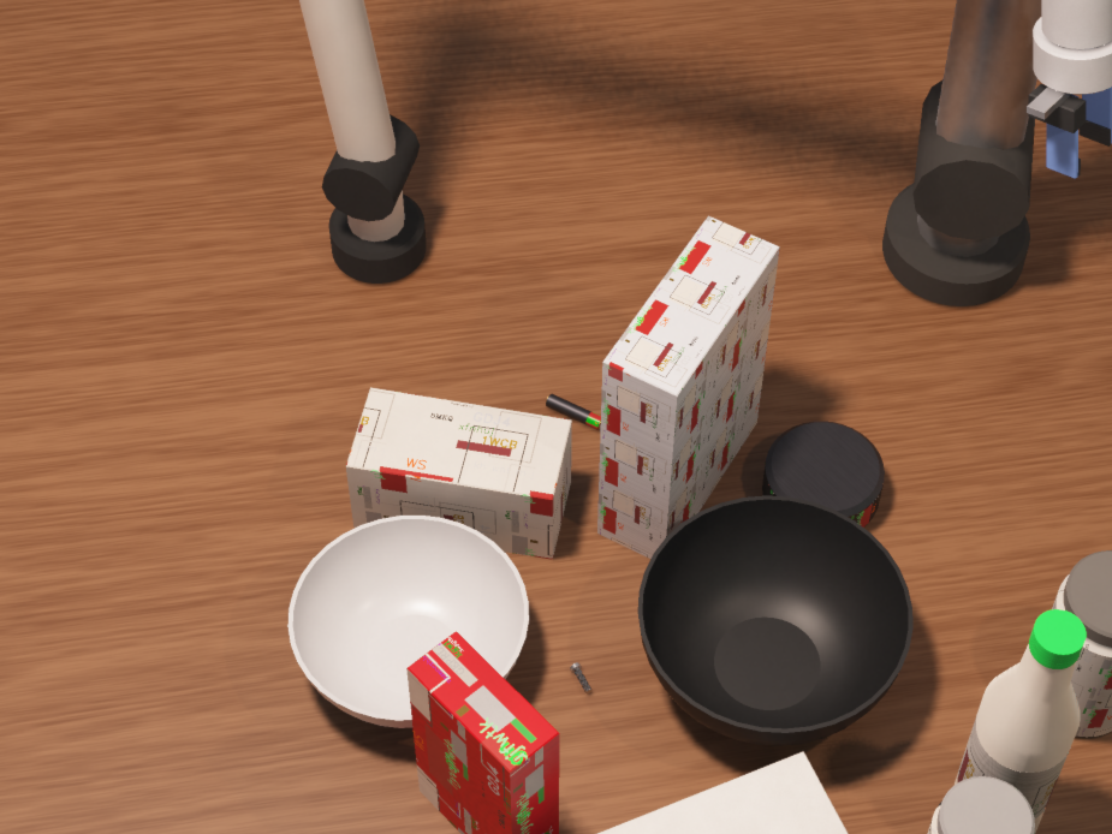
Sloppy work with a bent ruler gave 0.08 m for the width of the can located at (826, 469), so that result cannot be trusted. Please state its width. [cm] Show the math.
Depth ≈ 154.8 cm
Edge pixels: (770, 449), (882, 485)
Span in pixels = √((882 − 770)² + (485 − 449)²) = 118 px
Focal length ≈ 2190 px
Actual span = depth × span in pixels / focal length = 154.8 × 118 / 2190 = 8.3 cm
